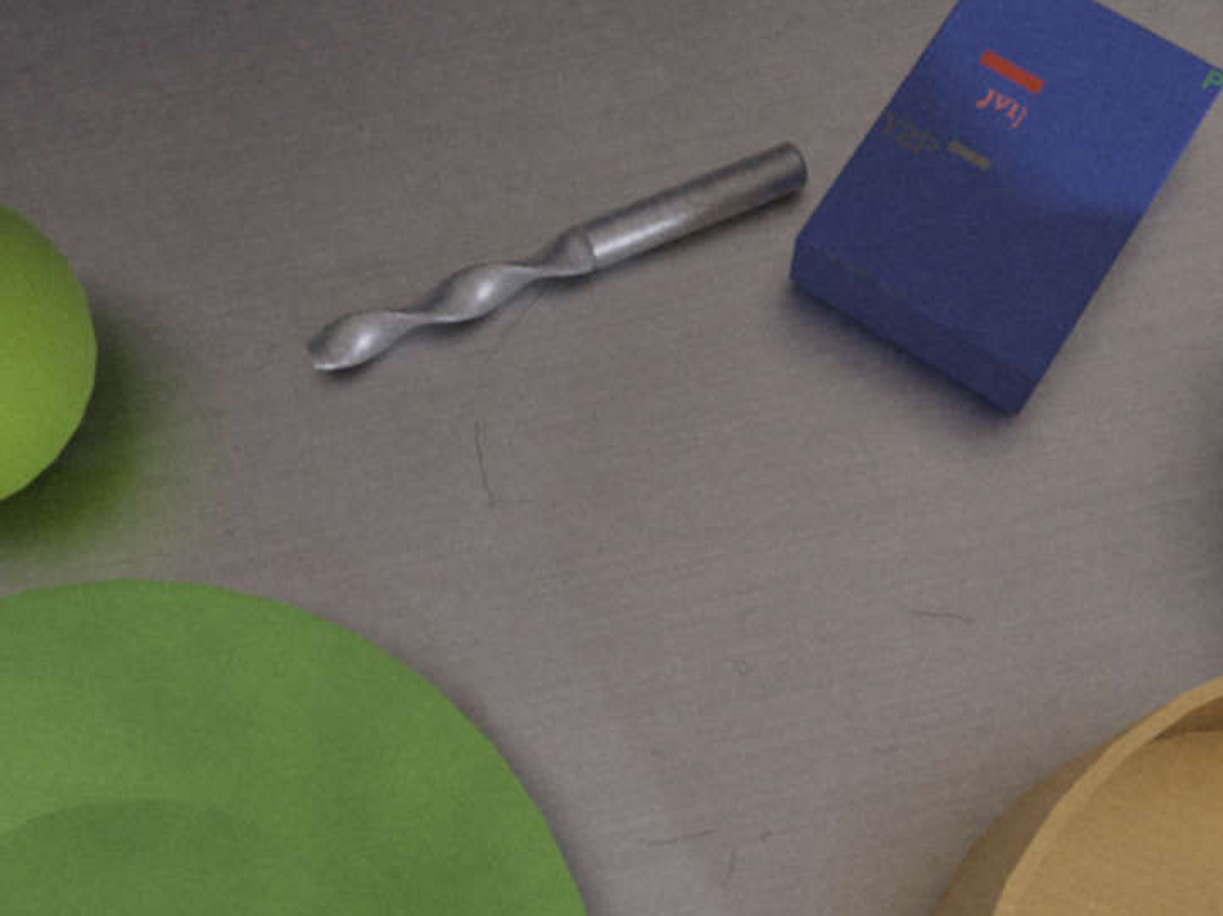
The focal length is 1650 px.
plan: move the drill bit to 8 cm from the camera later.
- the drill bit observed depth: 40 cm
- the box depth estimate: 39 cm
